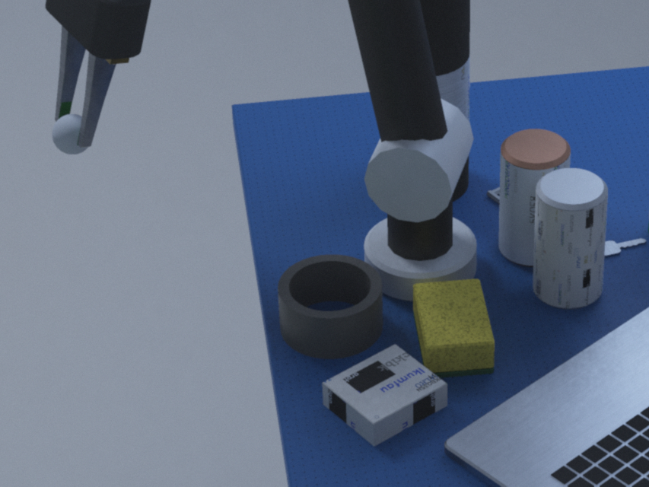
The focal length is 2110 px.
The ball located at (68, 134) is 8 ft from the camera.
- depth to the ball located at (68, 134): 8 ft
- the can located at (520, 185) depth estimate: 8 ft
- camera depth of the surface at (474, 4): 16 ft
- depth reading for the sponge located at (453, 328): 7 ft
